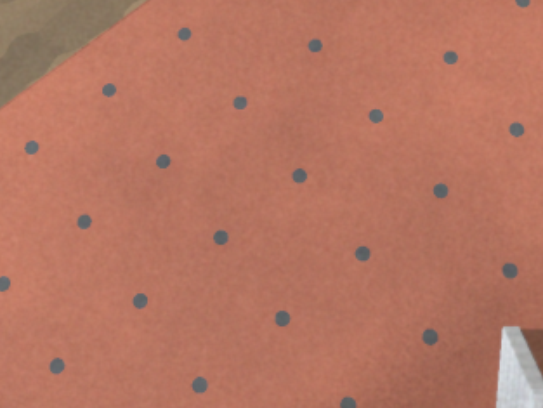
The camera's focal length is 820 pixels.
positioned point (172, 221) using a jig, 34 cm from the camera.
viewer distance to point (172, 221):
34 cm
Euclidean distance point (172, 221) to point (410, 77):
12 cm
